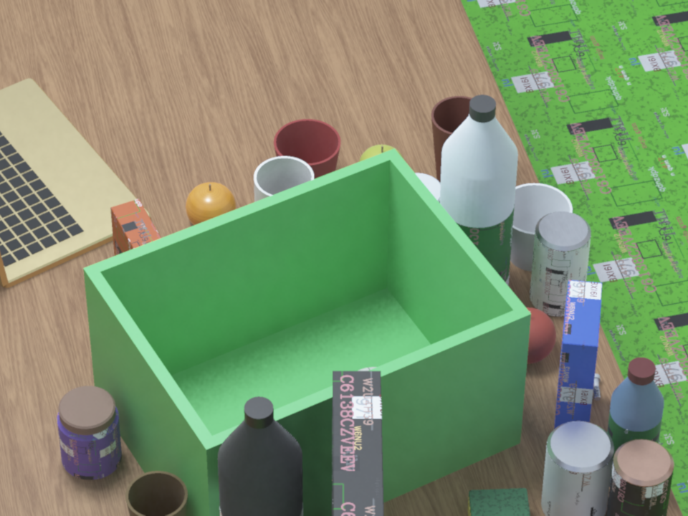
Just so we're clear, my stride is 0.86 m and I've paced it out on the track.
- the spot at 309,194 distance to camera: 3.05 m
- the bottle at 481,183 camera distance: 3.05 m
